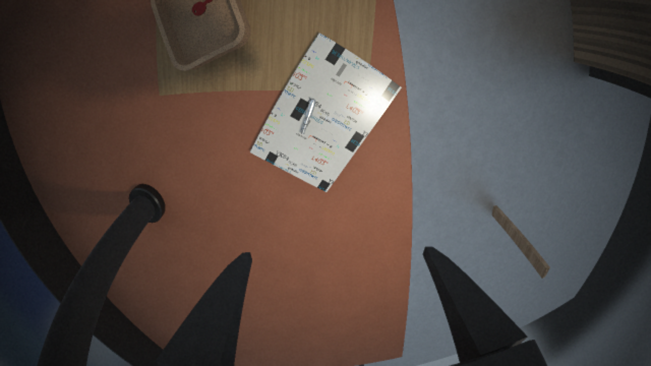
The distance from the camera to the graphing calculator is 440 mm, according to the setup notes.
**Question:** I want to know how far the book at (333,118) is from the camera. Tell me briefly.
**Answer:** The book at (333,118) sits about 396 mm away.

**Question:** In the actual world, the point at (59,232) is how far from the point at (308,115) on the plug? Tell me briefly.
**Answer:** About 923 mm apart.

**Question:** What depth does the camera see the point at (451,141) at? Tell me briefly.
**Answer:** About 1435 mm from the camera.

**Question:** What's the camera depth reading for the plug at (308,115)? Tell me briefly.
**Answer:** About 383 mm.

